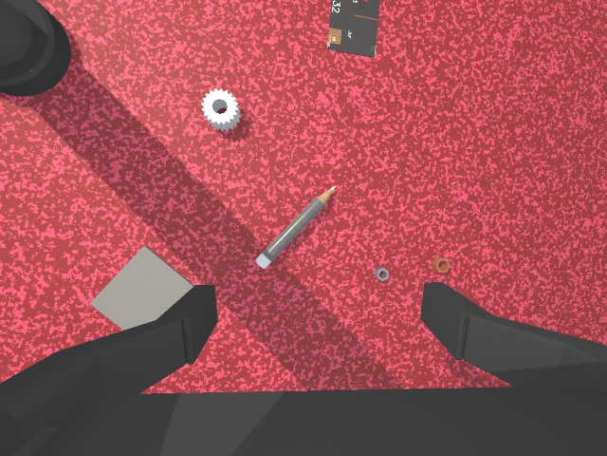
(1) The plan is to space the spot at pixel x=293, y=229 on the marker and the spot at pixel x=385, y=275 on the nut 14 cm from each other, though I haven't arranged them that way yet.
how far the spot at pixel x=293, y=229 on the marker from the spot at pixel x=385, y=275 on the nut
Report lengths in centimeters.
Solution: 12 cm.
